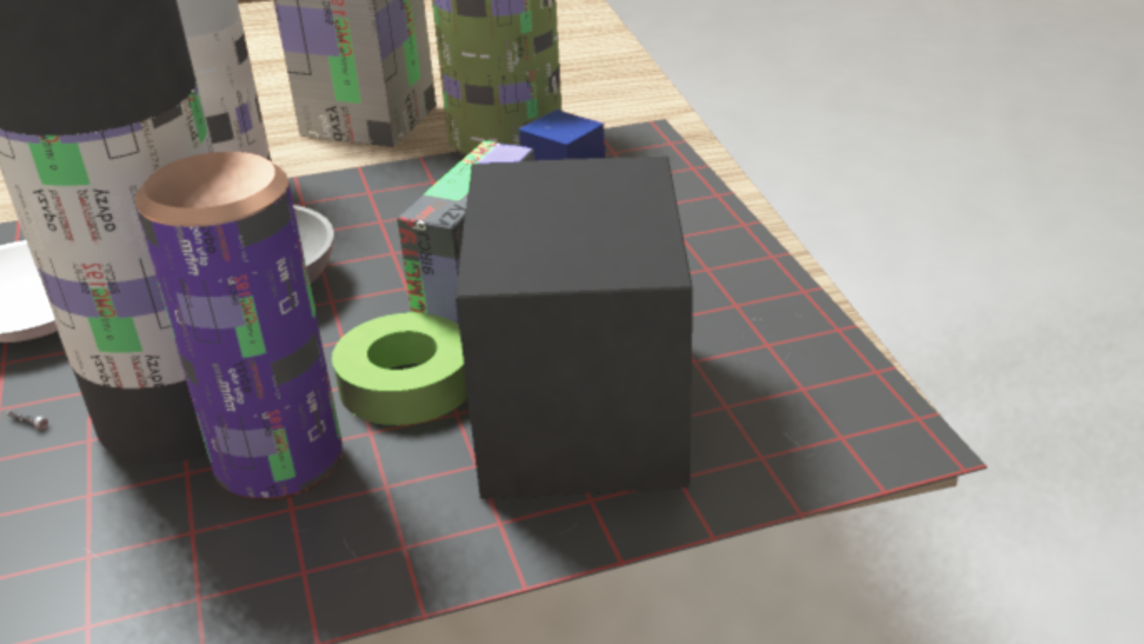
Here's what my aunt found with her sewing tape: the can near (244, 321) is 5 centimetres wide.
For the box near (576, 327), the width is 8 centimetres.
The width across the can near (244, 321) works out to 5 centimetres.
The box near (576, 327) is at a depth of 43 centimetres.
